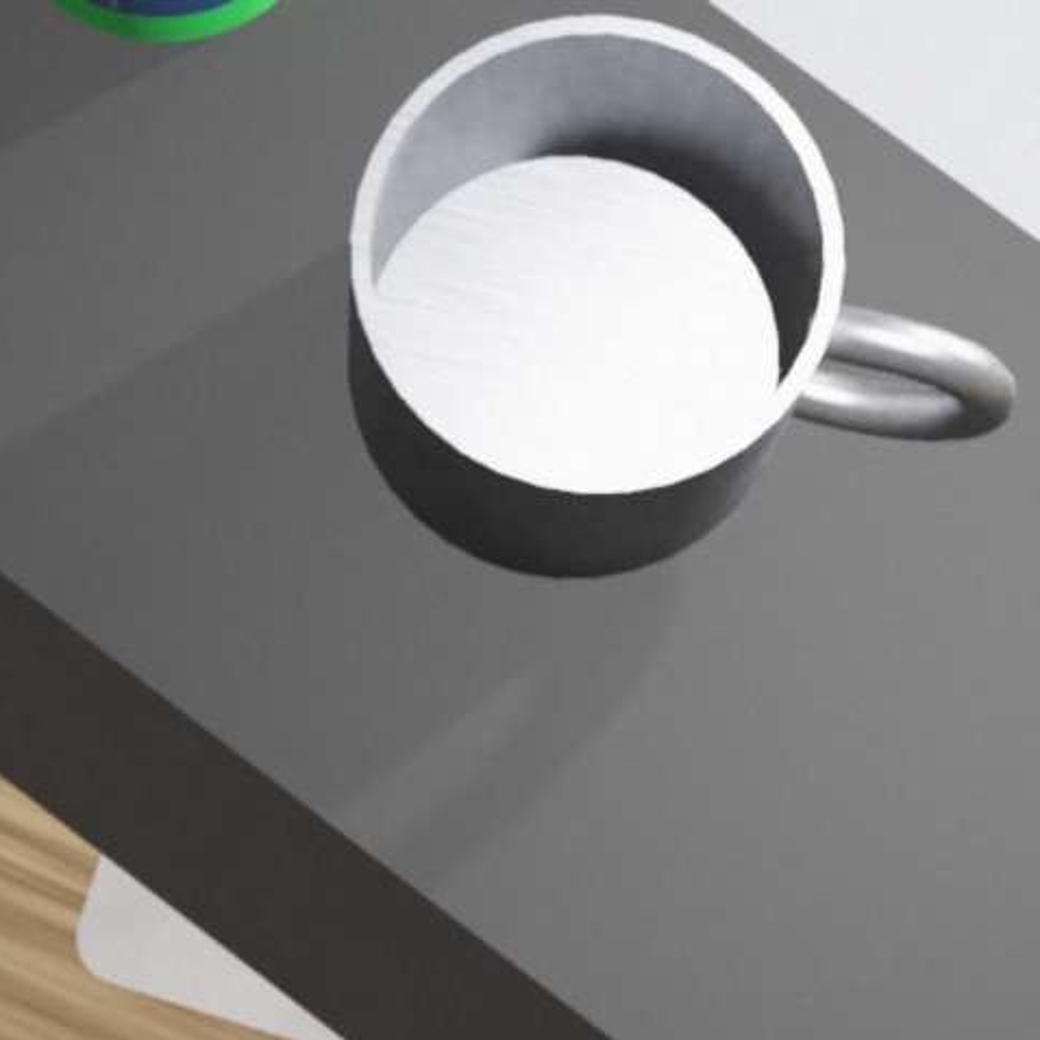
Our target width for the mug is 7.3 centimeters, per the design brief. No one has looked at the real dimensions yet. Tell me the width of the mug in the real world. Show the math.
Distance from the camera ≈ 74.4 cm
Endpoints: (351, 386), (834, 198)
Size in the image = √((834 - 351)² + (386 - 198)²) = 518 px
Focal length ≈ 4240 px
Actual size = distance from the camera · size in the image / focal length = 74.4 · 518 / 4240 = 9.1 cm
